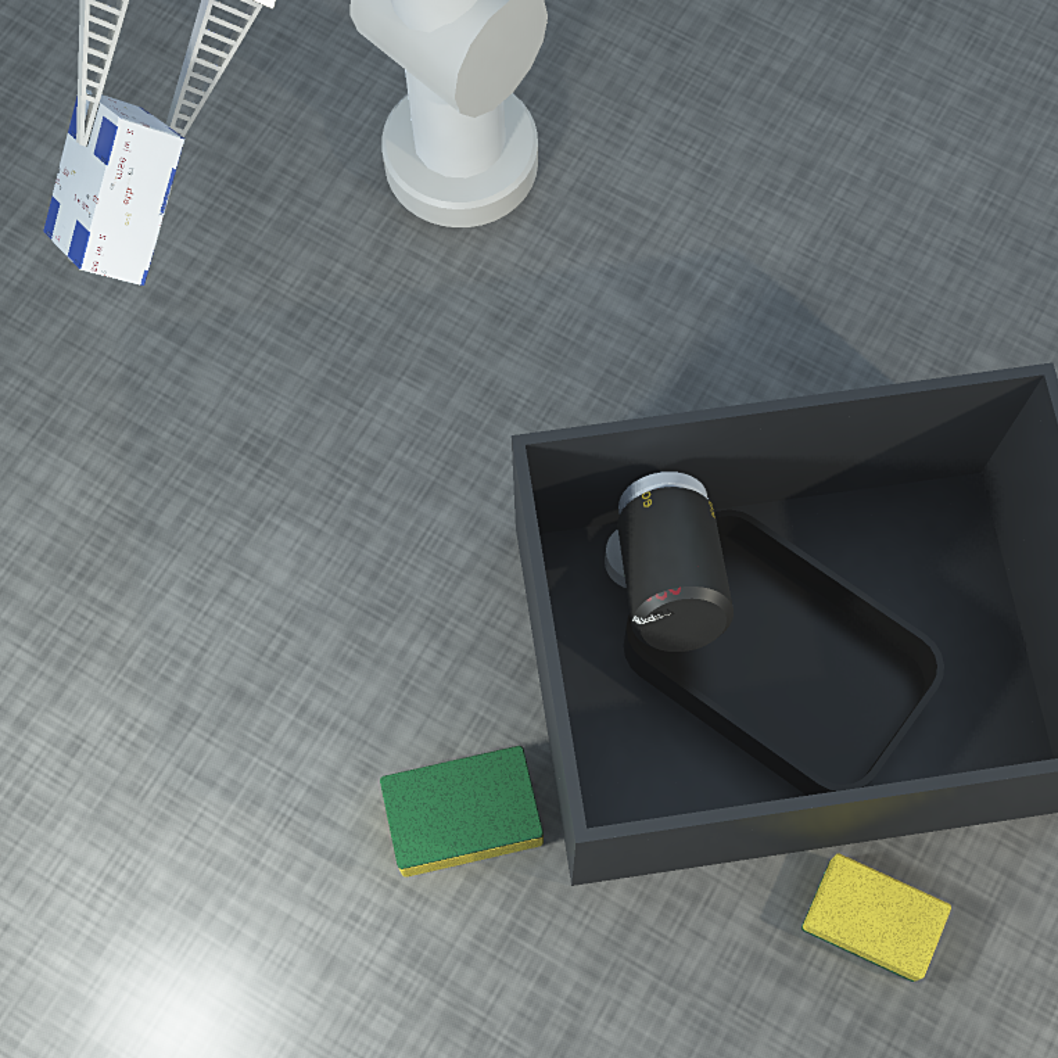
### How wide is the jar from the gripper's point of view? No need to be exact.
0.07 metres.

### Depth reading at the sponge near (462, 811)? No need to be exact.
1.14 metres.

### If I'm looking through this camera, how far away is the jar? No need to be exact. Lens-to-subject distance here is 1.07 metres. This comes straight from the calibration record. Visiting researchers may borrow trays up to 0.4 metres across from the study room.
1.07 metres.

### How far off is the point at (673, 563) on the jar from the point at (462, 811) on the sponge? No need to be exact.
0.25 metres.

